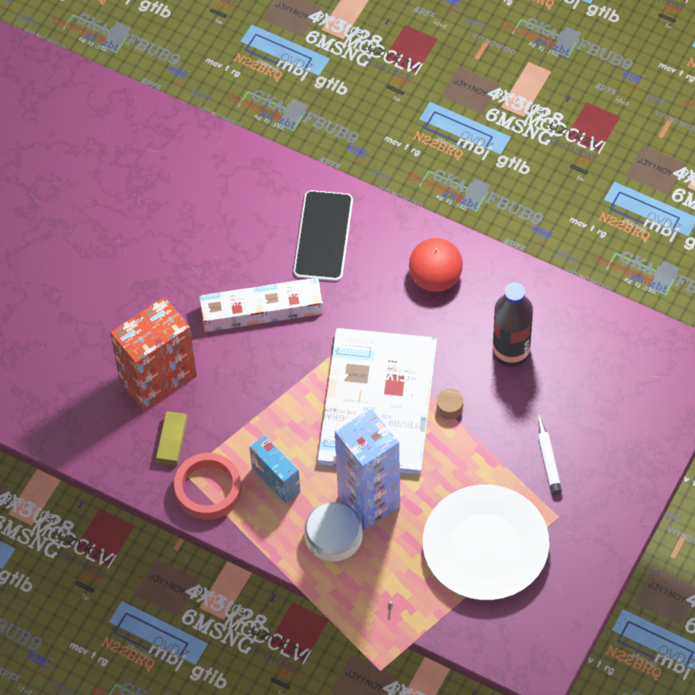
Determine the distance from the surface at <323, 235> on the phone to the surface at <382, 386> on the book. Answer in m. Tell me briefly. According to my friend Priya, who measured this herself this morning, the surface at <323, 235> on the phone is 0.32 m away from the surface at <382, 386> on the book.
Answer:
0.32 m, as you mentioned.
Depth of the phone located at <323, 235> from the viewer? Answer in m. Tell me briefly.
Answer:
5.07 m.
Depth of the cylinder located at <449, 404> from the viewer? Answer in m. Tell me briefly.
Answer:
Depth: 4.89 m.
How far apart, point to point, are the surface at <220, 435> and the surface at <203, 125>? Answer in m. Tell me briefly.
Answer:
0.62 m
